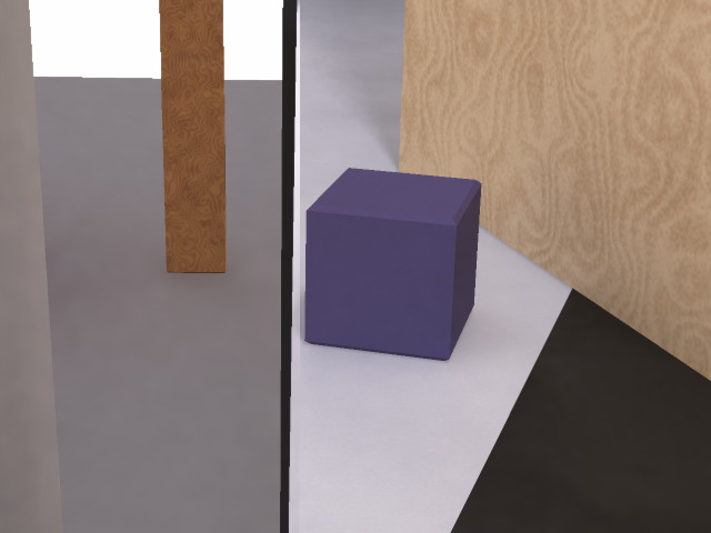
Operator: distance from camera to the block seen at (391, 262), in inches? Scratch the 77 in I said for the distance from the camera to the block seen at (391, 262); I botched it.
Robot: 11.7
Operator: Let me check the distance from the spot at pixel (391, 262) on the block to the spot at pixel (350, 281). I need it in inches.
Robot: 0.4
